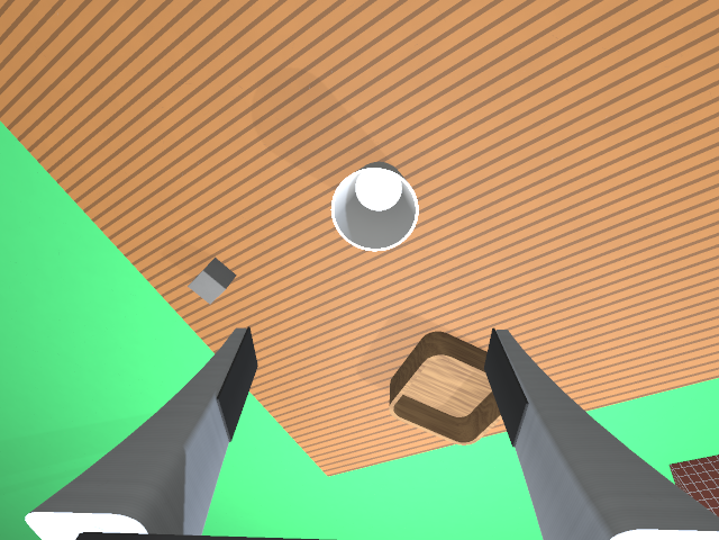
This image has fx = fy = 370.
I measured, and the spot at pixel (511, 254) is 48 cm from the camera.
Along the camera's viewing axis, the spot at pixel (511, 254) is 48 cm out.
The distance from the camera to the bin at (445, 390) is 60.2 cm.
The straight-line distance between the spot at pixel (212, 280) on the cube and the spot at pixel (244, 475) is 195.2 cm.
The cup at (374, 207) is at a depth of 46.2 cm.
